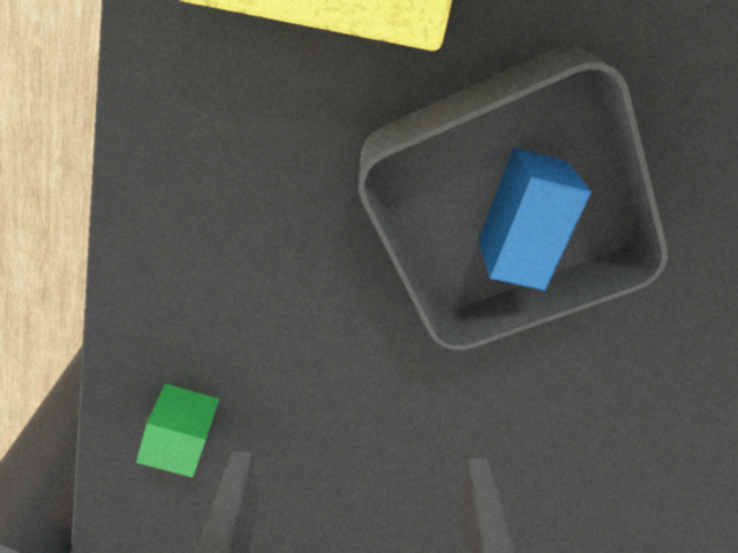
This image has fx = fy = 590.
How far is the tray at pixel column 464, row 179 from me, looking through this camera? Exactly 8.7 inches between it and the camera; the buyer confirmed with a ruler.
8.7 inches
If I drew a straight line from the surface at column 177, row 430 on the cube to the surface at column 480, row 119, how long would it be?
7.1 inches
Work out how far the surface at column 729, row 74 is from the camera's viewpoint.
8 inches
